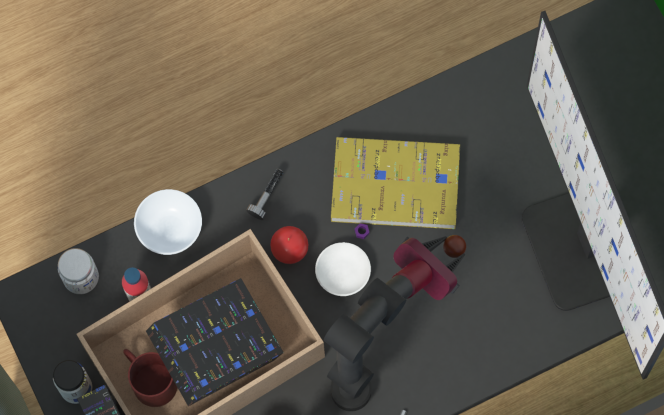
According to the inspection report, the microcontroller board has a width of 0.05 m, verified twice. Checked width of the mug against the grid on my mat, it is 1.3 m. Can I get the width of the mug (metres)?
I think there's been a mix-up: it looks like 0.07 m, not 1.3 m.

